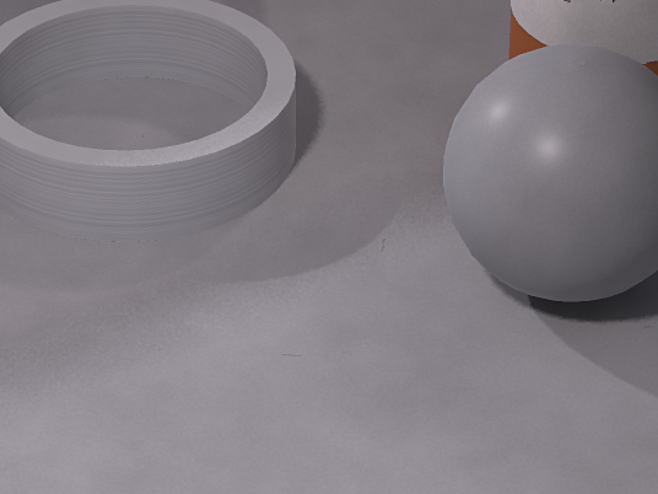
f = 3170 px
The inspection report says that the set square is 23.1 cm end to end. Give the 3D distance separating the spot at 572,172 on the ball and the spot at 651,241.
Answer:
2.9 cm
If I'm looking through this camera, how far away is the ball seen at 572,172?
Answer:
78.4 cm
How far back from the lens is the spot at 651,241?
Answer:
79.6 cm
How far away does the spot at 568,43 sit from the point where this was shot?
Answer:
85.1 cm
